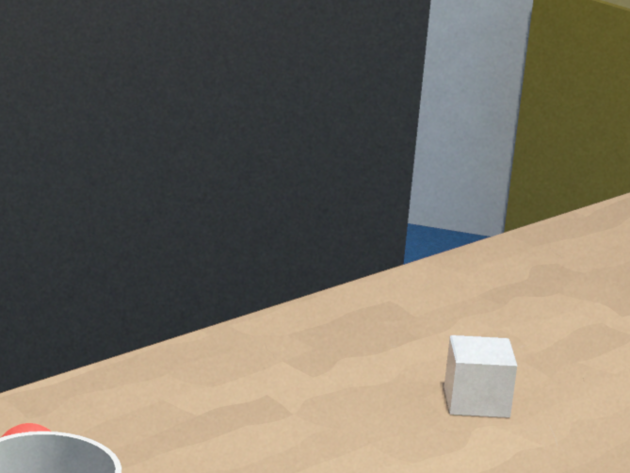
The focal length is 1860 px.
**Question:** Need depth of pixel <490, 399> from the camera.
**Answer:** 127.6 cm

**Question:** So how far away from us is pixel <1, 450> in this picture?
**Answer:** 101 cm

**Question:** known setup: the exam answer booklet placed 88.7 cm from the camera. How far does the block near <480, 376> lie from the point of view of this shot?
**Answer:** 126.9 cm

